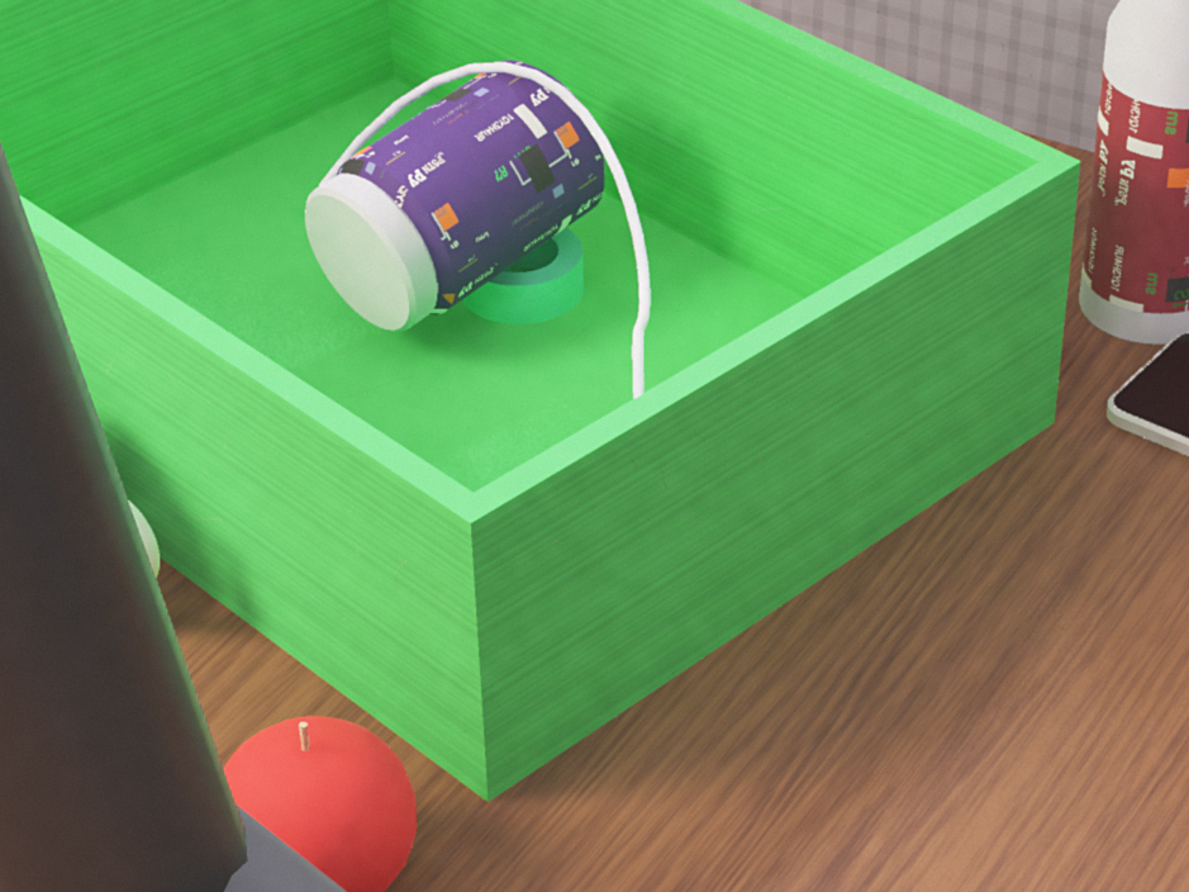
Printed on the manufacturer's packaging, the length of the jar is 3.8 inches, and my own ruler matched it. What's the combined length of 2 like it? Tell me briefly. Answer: That would be 7.6 inches.
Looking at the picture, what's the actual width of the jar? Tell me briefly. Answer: 2.2 inches
